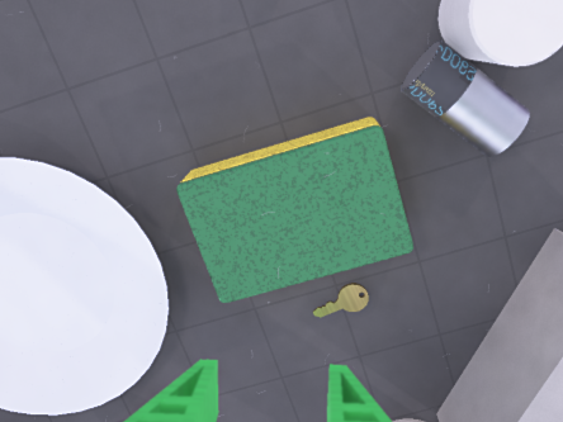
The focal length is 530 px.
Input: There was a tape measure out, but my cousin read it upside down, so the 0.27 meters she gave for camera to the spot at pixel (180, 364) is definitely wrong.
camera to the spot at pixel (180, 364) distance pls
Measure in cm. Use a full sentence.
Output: In camera coordinates, the spot at pixel (180, 364) has a depth of 35.9 cm.
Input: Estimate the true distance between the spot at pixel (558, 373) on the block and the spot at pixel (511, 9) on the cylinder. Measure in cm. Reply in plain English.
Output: Straight-line distance, the spot at pixel (558, 373) on the block to the spot at pixel (511, 9) on the cylinder: 18.2 cm.
